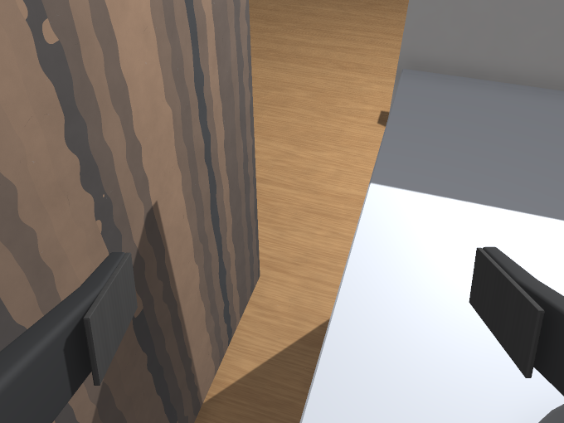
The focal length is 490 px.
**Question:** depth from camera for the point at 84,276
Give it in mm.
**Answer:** Approx. 615 mm

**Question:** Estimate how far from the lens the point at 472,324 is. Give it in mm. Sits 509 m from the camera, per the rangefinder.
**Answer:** Roughly 509 mm. The 509 m figure must have the wrong number or unit.

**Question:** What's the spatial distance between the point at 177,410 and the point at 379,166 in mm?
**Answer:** Approx. 707 mm

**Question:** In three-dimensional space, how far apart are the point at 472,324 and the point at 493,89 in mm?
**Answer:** Approx. 523 mm

